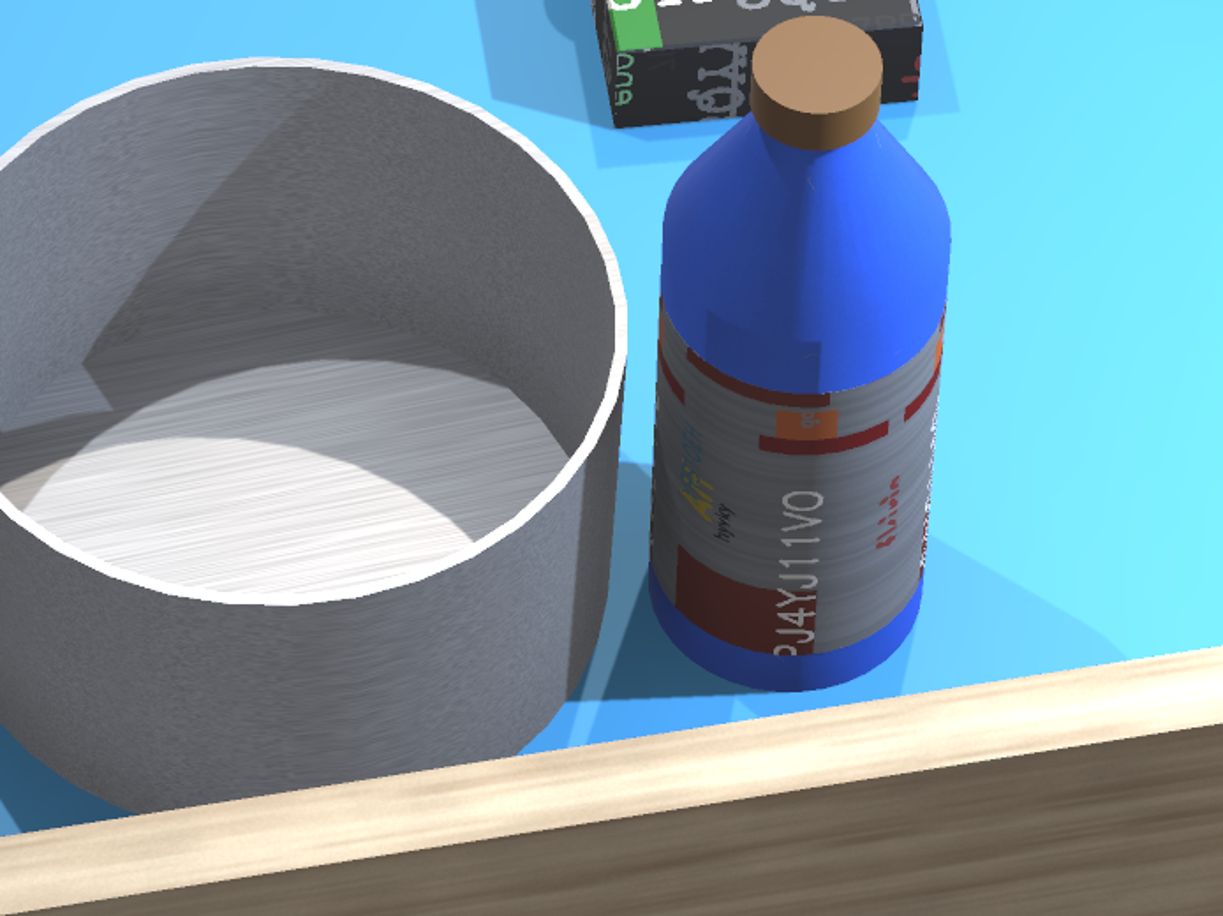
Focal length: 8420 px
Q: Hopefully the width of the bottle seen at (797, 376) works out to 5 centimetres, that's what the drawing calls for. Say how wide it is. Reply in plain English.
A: The true width of the bottle seen at (797, 376) is 7 centimetres.
